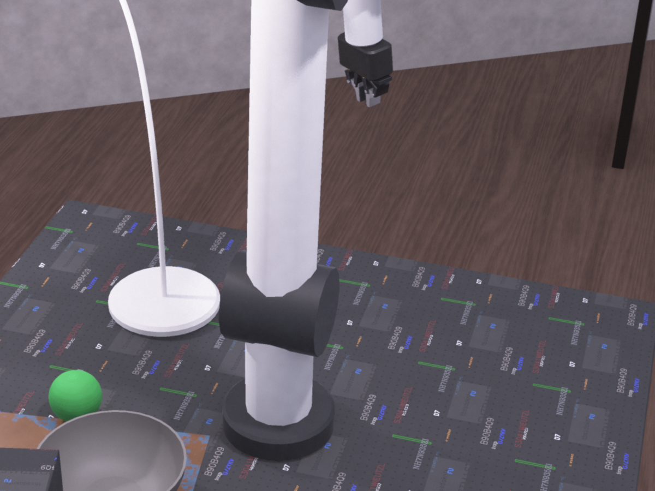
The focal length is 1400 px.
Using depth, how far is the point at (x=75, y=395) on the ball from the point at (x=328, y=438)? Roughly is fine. 0.3 m
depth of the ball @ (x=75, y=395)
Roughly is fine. 1.7 m
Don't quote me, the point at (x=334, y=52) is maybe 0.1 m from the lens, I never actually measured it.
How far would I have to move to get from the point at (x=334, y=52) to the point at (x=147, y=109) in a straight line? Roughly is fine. 2.6 m
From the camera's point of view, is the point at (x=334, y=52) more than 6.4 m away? nope
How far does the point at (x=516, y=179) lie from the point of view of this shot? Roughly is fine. 4 m
